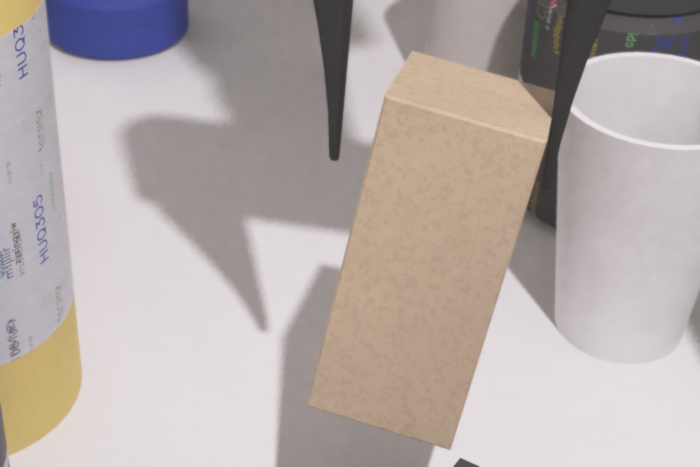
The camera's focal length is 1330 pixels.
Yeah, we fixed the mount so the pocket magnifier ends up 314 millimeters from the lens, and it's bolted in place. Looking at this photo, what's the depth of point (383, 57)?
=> approx. 724 millimeters
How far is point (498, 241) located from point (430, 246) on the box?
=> approx. 20 millimeters
